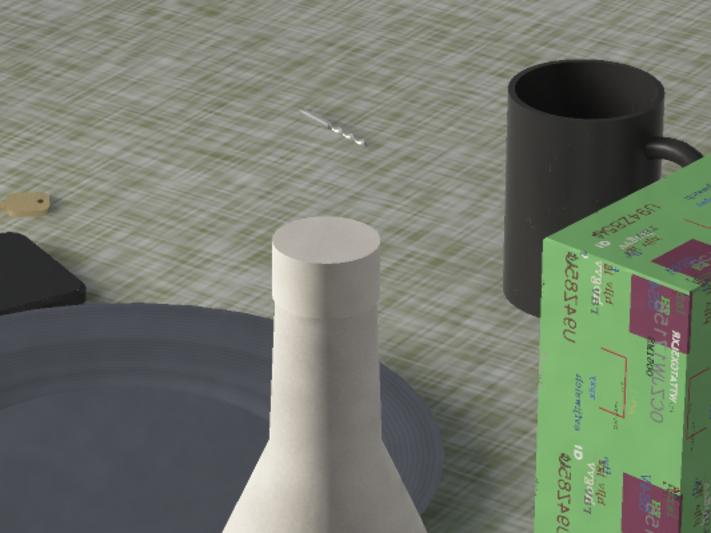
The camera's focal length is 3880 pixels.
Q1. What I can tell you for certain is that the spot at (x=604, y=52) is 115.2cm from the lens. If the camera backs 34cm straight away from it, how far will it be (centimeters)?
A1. 149.2

